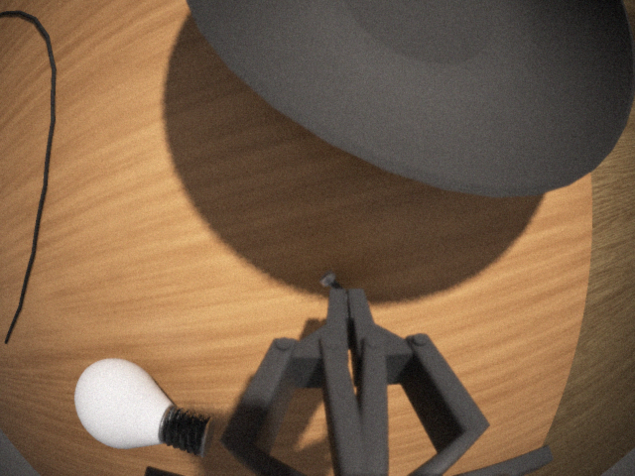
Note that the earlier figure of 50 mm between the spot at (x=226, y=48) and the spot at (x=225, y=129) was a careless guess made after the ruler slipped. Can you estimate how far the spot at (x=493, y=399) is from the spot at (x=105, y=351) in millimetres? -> About 265 mm, straight-line.
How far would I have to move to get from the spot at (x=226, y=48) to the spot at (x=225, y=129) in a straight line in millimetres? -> About 58 mm, straight-line.
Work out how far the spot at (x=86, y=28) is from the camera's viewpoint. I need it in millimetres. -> 103 mm or so.
